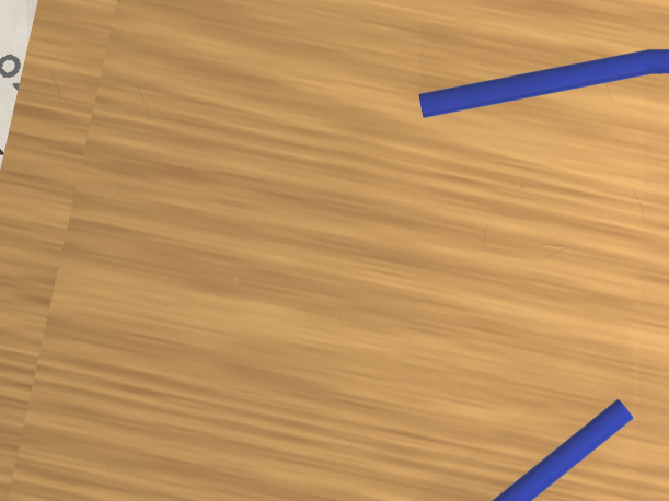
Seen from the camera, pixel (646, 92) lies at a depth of 72 centimetres.
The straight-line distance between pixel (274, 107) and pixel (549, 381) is 7.9 centimetres.
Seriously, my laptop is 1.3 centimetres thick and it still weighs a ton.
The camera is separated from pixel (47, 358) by 71.6 centimetres.
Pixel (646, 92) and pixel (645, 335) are 4.9 centimetres apart.
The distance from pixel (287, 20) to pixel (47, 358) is 8.4 centimetres.
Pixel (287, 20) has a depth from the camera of 72.4 centimetres.
